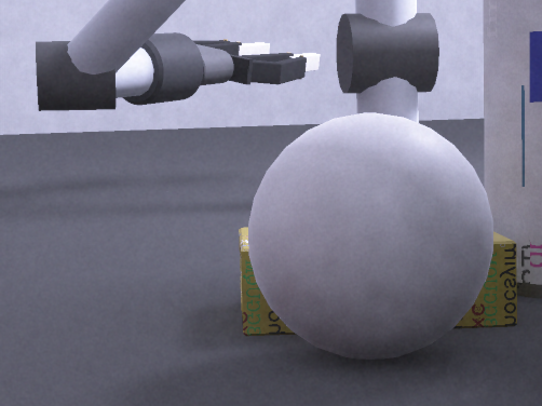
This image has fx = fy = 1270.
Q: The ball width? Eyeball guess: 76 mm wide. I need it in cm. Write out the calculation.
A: Depth ~ 33.4 cm
Edges: (248, 236), (492, 236)
Apparent size = 492 - 248 = 244 px
Actual size = depth * apparent size / focal length = 33.4 * 244 / 1270 = 6.4 cm
